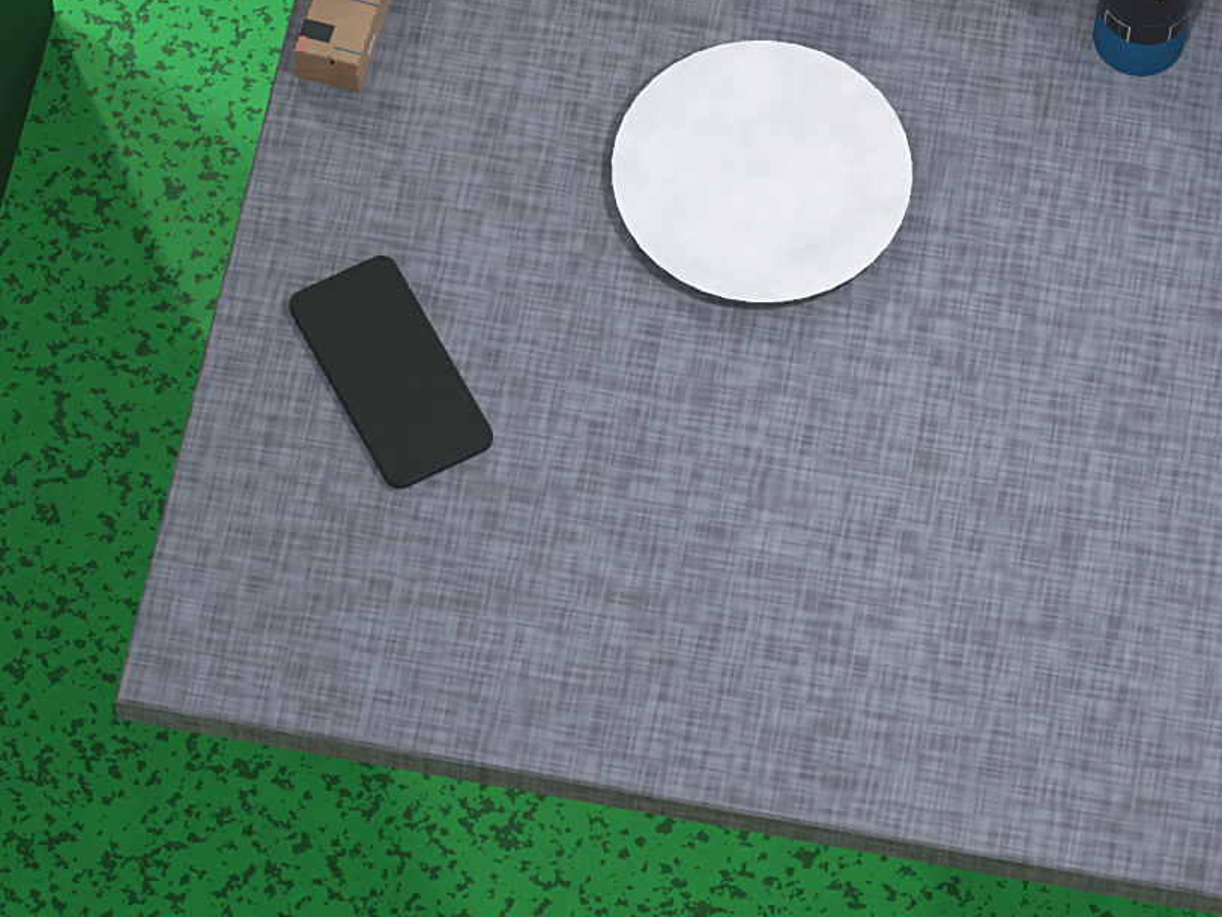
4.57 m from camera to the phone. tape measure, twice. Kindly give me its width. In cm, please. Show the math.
Depth ≈ 457.0 cm, as given
Edges: (339, 400), (440, 343)
Size in pixels = √((440 - 339)² + (400 - 343)²) = 116 px
Focal length ≈ 5490 px
True size = depth · size in pixels / focal length = 457.0 · 116 / 5490 = 9.7 cm
